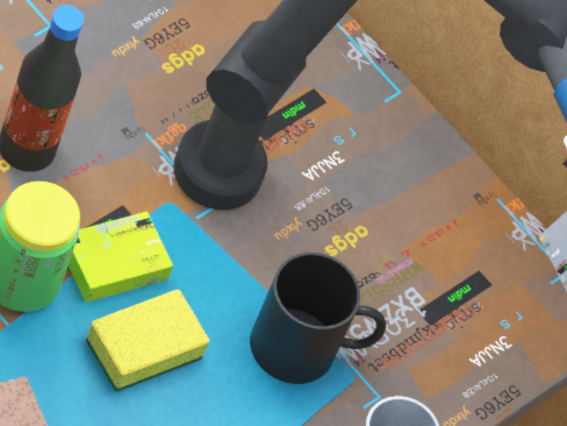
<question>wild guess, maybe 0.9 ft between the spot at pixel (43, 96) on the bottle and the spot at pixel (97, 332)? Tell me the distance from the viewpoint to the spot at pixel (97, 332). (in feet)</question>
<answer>13.8 ft.</answer>
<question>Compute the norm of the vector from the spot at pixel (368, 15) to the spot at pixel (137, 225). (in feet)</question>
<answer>1.4 ft.</answer>
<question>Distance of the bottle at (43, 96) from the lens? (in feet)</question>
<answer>13.9 ft.</answer>
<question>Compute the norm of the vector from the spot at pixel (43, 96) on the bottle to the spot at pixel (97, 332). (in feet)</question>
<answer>0.8 ft.</answer>
